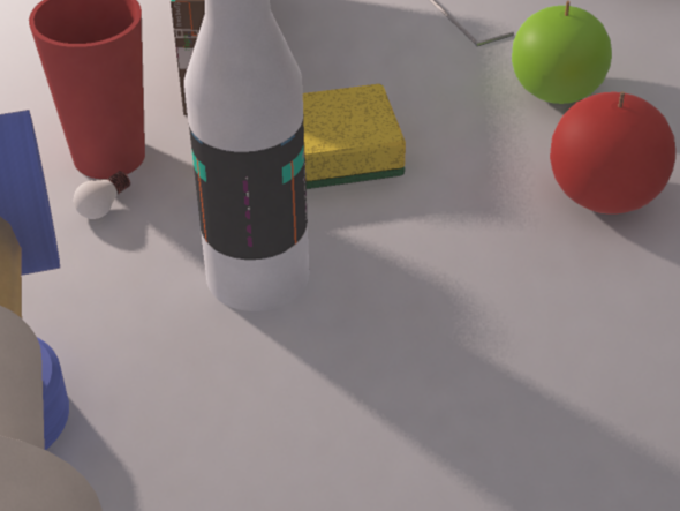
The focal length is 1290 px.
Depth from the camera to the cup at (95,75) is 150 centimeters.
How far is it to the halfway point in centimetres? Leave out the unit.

75

